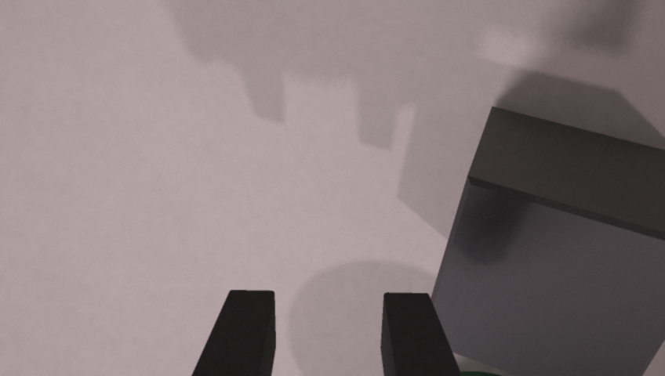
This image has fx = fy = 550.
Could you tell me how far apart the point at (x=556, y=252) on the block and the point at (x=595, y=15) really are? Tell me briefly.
About 55 mm.
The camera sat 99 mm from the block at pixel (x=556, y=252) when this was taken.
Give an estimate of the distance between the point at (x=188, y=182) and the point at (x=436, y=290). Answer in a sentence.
I get 99 mm.
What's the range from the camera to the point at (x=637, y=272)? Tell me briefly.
95 mm from the camera.
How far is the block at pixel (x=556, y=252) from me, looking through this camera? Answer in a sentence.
The depth is 99 mm.
